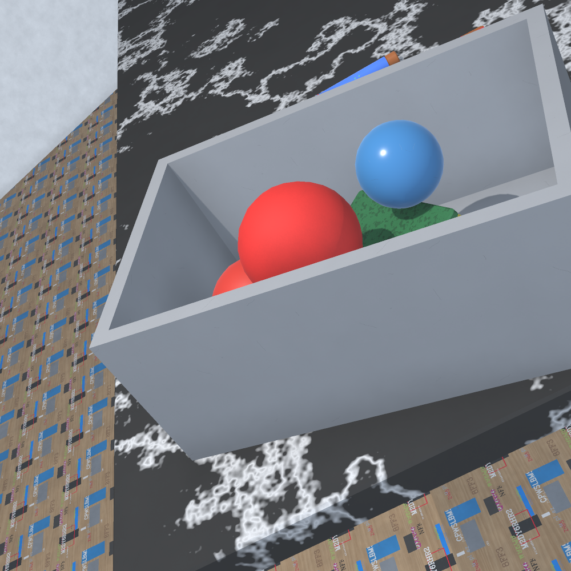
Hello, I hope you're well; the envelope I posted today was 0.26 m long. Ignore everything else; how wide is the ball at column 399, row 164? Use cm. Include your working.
Depth ≈ 56.8 cm
Opposite edges: (355, 164), (443, 164)
Size in pixels = 443 - 355 = 88 px
Focal length ≈ 900 px
True size = depth * size in pixels / focal length = 56.8 * 88 / 900 = 5.6 cm
